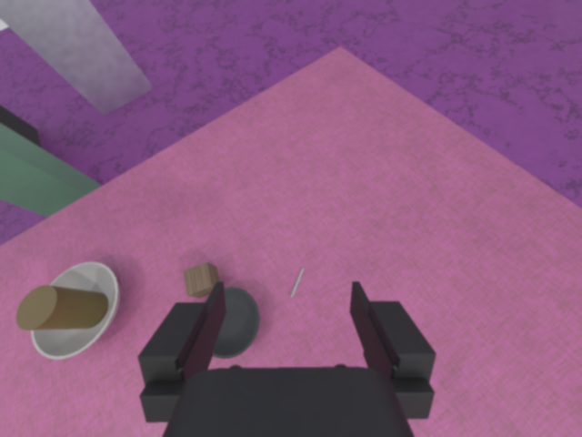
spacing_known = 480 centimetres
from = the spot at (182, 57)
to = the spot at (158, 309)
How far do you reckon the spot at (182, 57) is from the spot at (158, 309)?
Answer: 480 centimetres.
